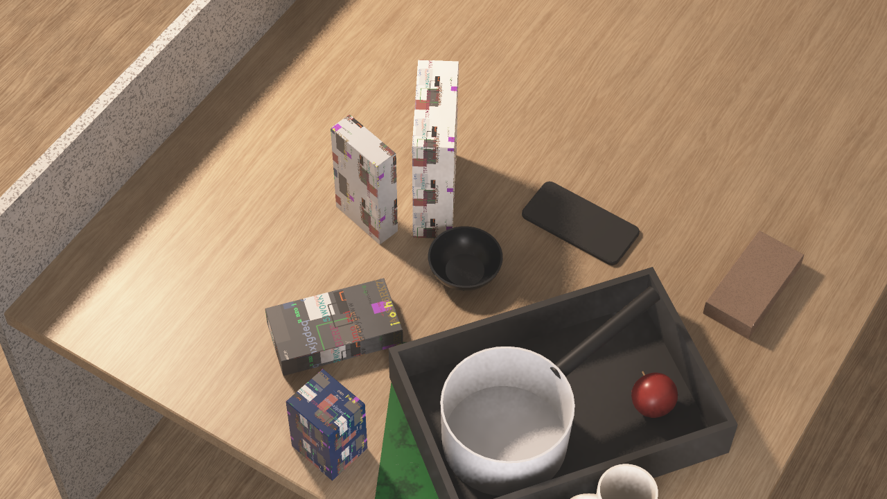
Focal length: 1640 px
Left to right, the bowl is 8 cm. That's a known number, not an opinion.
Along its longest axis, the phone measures 12 cm.
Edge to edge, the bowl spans 8 cm.
